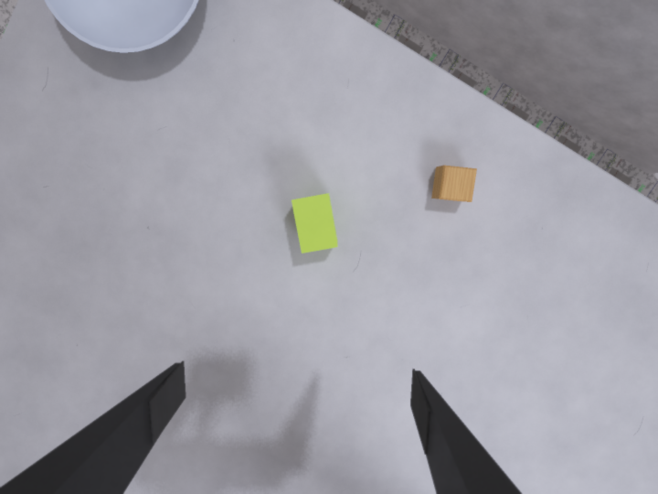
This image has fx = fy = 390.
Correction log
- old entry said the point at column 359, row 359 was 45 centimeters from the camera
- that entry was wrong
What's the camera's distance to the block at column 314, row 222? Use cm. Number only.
31.4
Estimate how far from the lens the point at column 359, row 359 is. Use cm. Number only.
37.8
